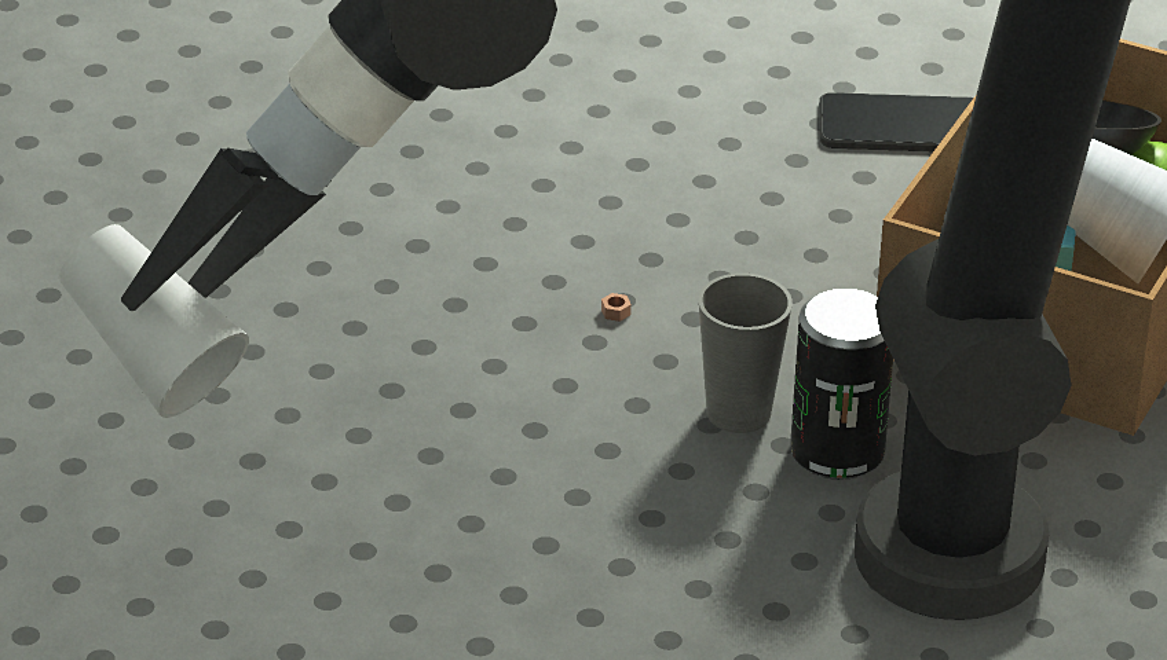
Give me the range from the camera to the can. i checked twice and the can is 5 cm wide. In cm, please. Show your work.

Real size = 5.0 cm (from the question)
Edges: (794, 380), (889, 387)
Apparent size = sqrt((889 - 794)^2 + (387 - 380)^2) = 95 px
Focal length ≈ 3780 px
Distance = focal length * real size / apparent size = 3780 * 5.0 / 95 = 198.9 cm
